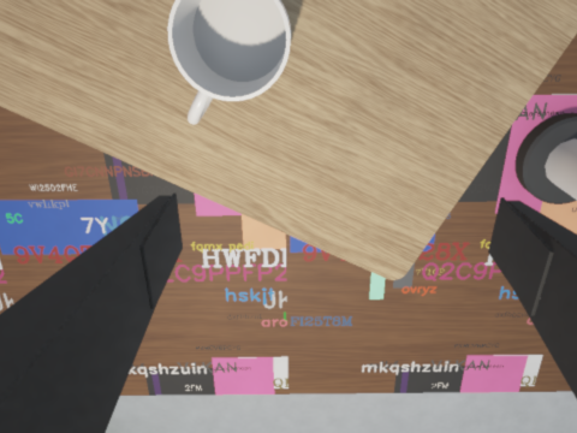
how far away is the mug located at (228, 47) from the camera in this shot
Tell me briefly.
The camera is separated from the mug located at (228, 47) by 16.3 inches.
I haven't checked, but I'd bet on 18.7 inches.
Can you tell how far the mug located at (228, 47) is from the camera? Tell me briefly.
The range from the camera to the mug located at (228, 47) is 16.3 inches.
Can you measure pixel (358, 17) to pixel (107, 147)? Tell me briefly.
The straight-line distance between pixel (358, 17) and pixel (107, 147) is 10.7 inches.
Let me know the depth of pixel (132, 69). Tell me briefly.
The camera is separated from pixel (132, 69) by 16.8 inches.
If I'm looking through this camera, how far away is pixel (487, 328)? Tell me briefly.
Seen from the camera, pixel (487, 328) lies at a depth of 21.7 inches.
